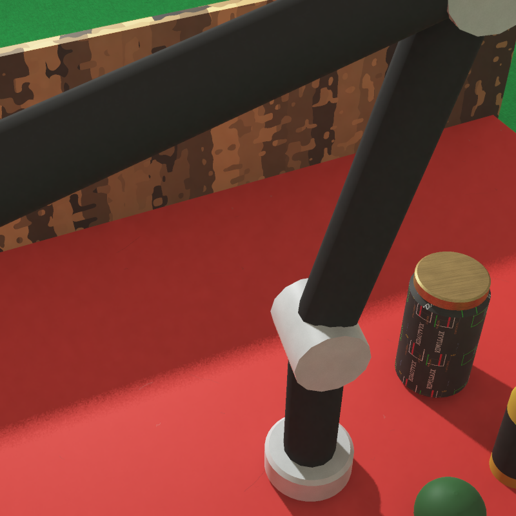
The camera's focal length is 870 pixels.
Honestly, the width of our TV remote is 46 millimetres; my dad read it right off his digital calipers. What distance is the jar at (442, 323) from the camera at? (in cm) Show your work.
Physical size ≈ 8.0 cm
Opposite edges: (404, 314), (480, 334)
Size in pixels = √((480 − 404)² + (334 − 314)²) = 79 px
Depth = focal length × physical size / size in pixels = 870 × 8.0 / 79 = 88.1 cm
